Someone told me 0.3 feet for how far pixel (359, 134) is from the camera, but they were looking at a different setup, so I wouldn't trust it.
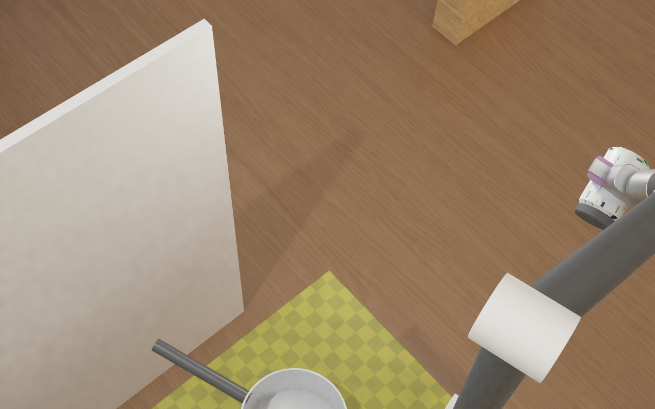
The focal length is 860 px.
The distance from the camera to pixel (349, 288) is 7.8 feet.
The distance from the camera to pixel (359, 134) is 8.7 feet.
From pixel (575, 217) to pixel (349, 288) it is 2.3 feet.
